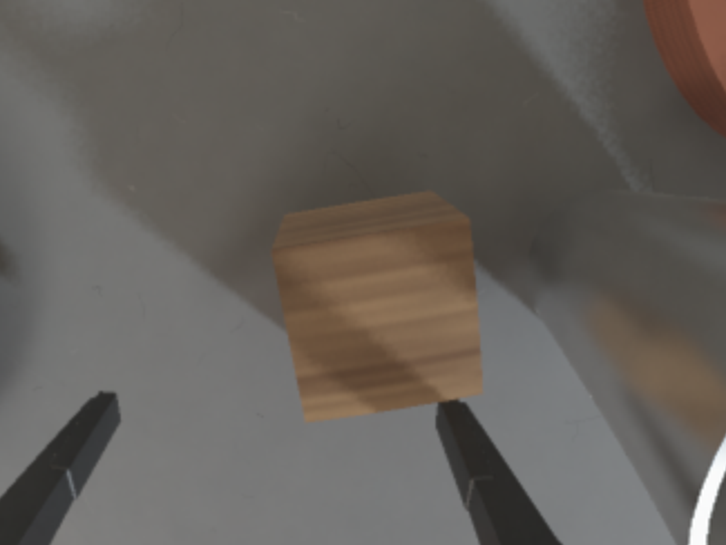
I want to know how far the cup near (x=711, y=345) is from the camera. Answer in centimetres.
6.9 centimeters
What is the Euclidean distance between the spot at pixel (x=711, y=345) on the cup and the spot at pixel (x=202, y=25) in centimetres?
14.2 centimeters
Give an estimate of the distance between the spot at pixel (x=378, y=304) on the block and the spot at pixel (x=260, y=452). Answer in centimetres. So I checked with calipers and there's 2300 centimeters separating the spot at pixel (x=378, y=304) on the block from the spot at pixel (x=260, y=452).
Roughly 8.8 centimeters. The 2300 centimeters figure must have the wrong number or unit.
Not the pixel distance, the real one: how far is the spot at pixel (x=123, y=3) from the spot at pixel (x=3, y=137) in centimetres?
5.7 centimeters
